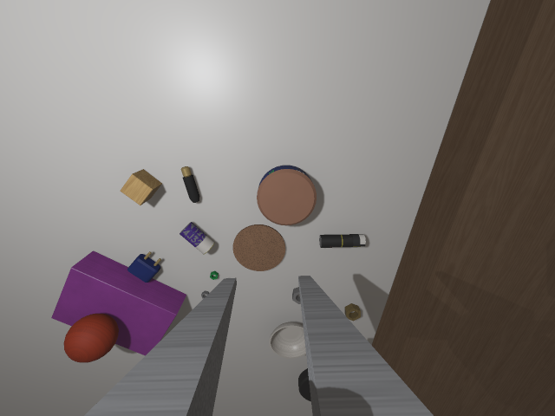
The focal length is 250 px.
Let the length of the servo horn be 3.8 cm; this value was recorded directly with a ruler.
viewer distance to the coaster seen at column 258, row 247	41.3 cm
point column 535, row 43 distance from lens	100.3 cm
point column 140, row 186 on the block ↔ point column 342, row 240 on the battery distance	30.5 cm
